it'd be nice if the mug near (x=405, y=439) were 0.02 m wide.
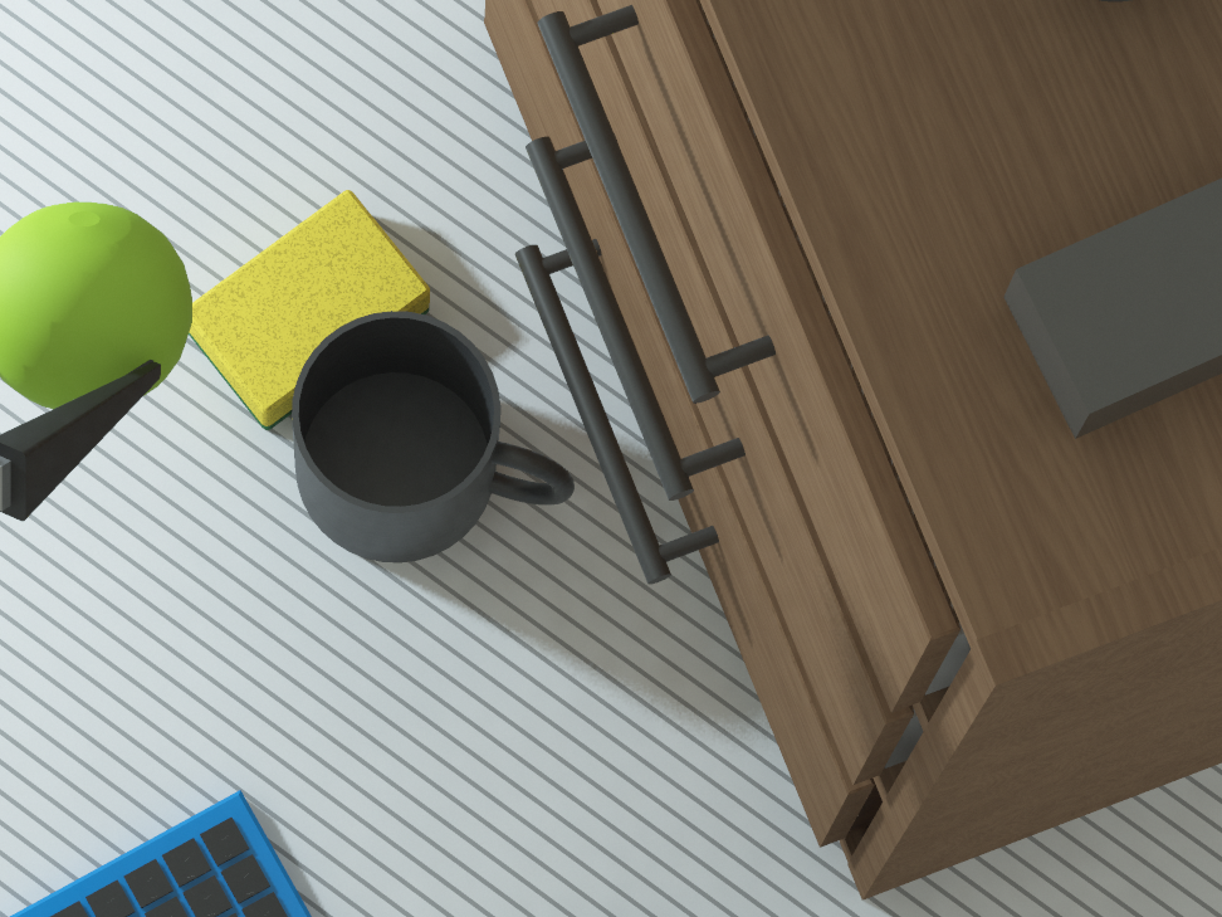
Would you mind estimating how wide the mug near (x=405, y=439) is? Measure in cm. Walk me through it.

Distance from the camera ≈ 212.5 cm
Endpoints: (311, 518), (494, 383)
Size in pixels = sqrt((494 - 311)^2 + (518 - 383)^2) = 227 px
Focal length ≈ 4840 px
True size = distance from the camera * size in pixels / focal length = 212.5 * 227 / 4840 = 10.0 cm
